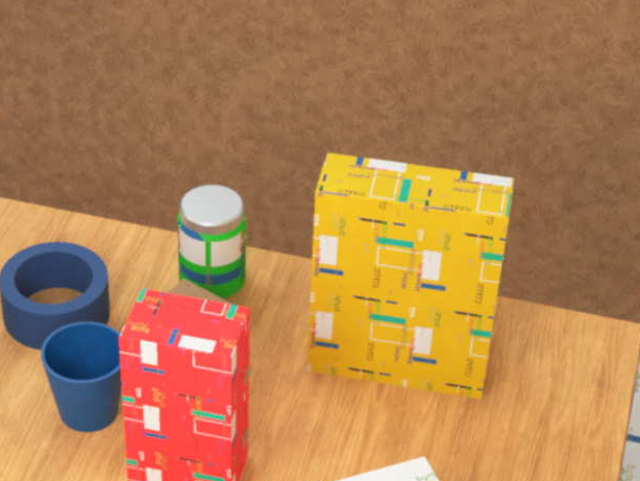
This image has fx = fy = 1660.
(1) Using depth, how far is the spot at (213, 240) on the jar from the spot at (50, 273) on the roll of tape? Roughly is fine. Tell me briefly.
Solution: 17cm
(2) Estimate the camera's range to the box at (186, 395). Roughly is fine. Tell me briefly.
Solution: Depth: 137cm.
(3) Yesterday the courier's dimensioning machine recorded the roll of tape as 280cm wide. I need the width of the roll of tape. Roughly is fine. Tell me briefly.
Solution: I think there's been a mix-up: it looks like 11cm, not 280cm.
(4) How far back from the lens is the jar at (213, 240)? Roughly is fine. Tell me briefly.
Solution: About 159cm.
